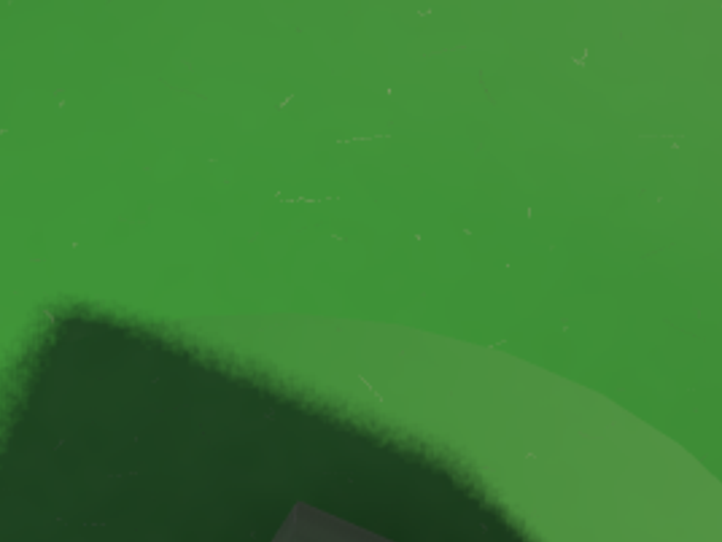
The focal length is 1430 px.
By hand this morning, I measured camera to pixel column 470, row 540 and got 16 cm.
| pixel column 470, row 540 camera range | 16 cm |
